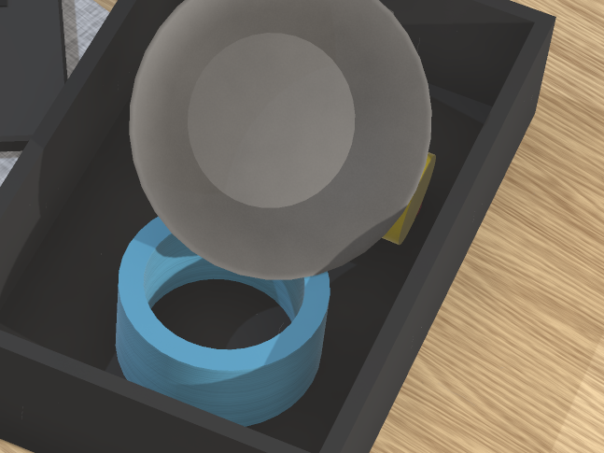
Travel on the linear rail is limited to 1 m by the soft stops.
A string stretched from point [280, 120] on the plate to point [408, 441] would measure 0.16 m.
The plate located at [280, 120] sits 1.39 m from the camera.
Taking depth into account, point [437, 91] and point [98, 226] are 0.2 m apart.
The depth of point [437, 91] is 1.52 m.
